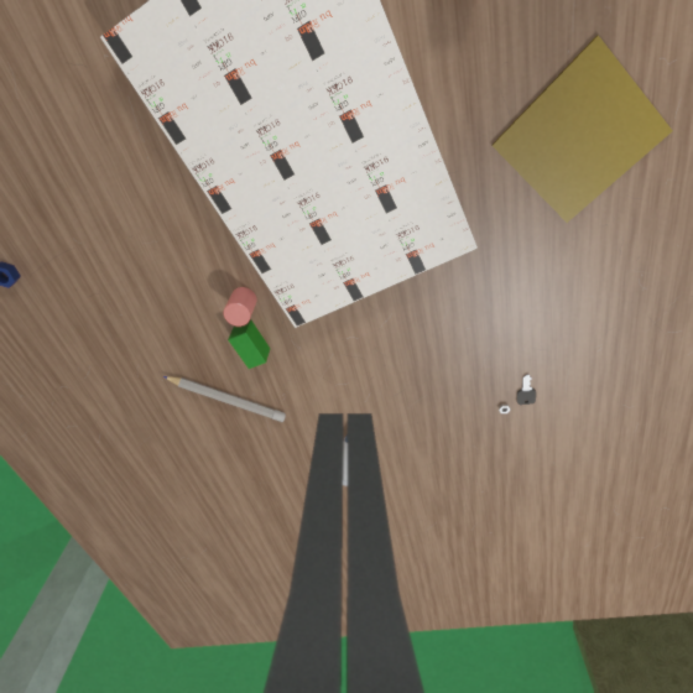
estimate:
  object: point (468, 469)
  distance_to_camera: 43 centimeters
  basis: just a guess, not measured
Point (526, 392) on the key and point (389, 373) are 14 centimeters apart.
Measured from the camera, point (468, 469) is 55.8 centimeters away.
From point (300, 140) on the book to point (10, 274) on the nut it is 29 centimeters.
